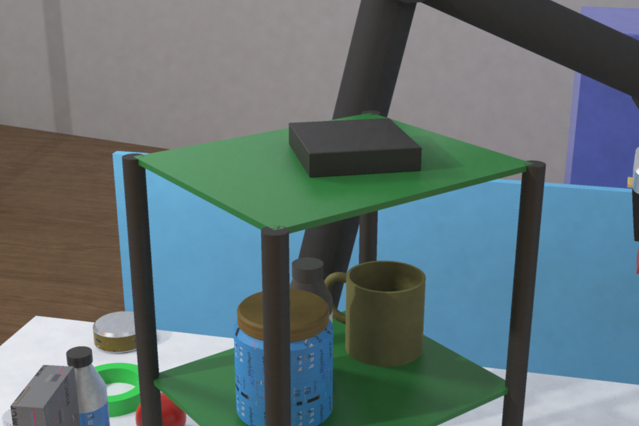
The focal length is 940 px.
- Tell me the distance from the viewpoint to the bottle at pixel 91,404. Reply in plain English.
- Somewhere near 43.6 in.
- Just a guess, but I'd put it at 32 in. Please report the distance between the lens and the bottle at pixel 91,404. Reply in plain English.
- I'd say 43.6 in.
